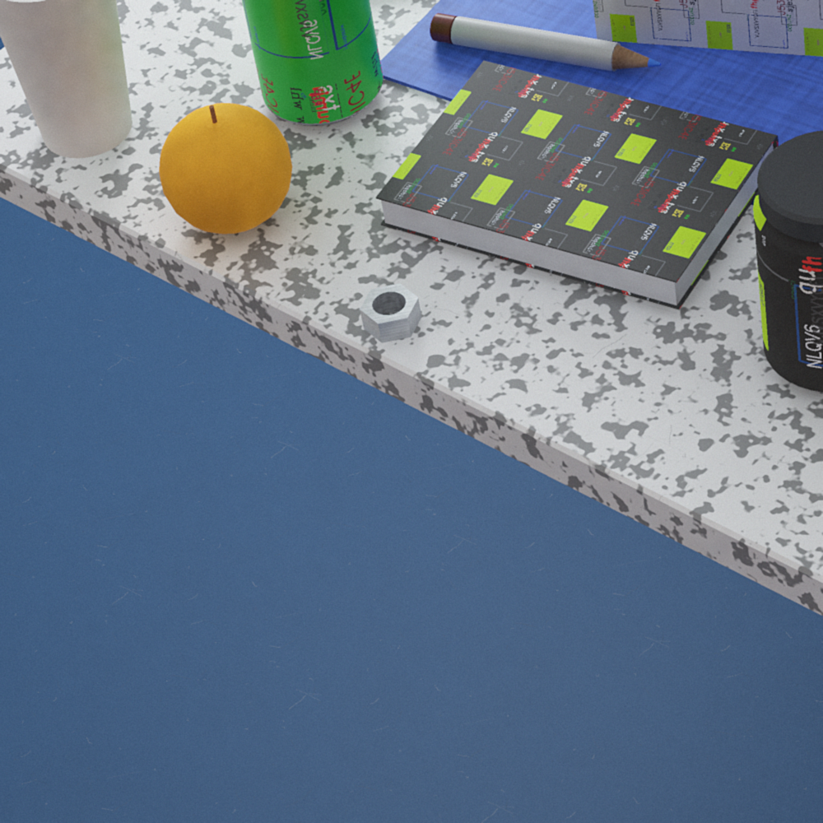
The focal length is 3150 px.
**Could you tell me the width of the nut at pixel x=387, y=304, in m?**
Approx. 0.03 metres.

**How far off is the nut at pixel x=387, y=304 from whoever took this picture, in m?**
Approx. 1.57 metres.

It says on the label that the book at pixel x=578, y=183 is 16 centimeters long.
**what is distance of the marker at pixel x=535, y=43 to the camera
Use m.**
Approx. 1.57 metres.

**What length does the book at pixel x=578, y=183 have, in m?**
0.16 metres.

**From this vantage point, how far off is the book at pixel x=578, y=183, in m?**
Approx. 1.48 metres.

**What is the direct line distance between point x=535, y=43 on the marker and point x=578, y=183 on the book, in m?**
Approx. 0.12 metres.

